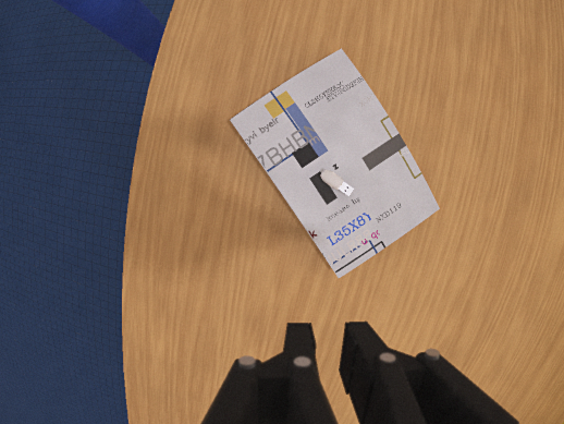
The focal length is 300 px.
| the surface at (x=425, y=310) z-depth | 0.319 m |
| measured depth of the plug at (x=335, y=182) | 0.253 m |
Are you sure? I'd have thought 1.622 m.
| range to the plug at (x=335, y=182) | 0.253 m |
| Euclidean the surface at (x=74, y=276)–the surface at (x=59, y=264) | 0.093 m |
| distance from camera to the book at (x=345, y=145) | 0.26 m |
